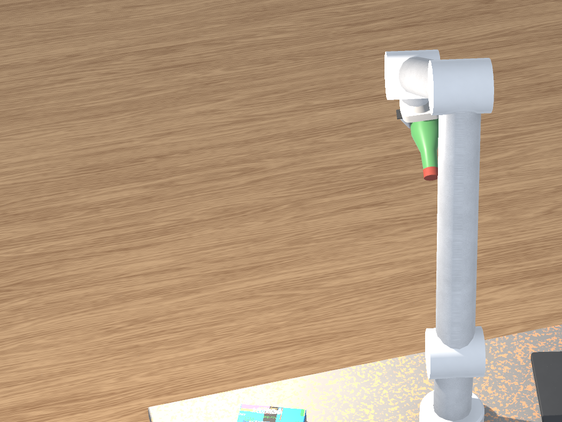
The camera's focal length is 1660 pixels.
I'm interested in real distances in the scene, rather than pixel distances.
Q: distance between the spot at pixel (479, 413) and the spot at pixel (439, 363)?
17 centimeters

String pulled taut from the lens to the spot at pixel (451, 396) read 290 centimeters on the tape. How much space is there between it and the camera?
290 centimeters

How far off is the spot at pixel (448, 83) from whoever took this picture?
260 centimeters

